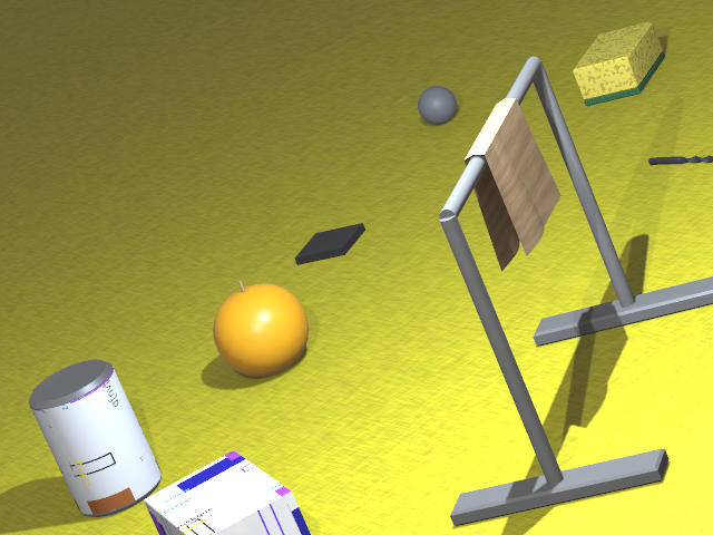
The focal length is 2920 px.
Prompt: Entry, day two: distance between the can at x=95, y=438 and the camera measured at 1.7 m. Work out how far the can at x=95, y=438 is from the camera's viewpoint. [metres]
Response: It's 1.7 m away.

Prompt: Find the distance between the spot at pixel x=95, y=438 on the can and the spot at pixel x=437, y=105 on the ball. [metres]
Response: I get 0.54 m.

